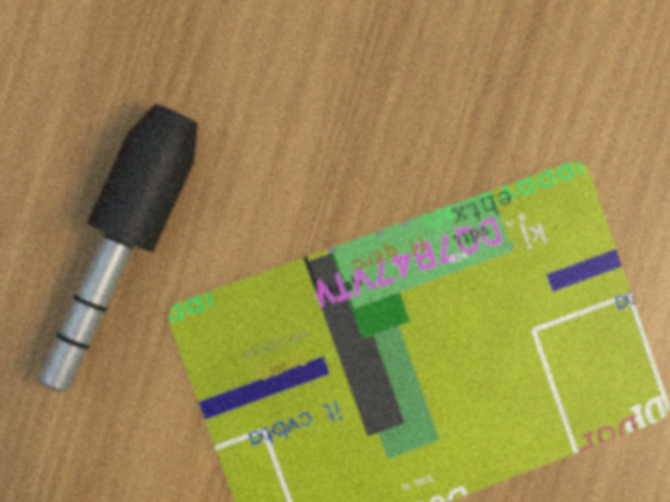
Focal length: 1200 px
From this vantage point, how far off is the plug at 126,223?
21.6 cm.
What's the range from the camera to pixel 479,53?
23.2 cm.
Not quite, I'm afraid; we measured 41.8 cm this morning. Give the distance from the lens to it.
41.8 cm.
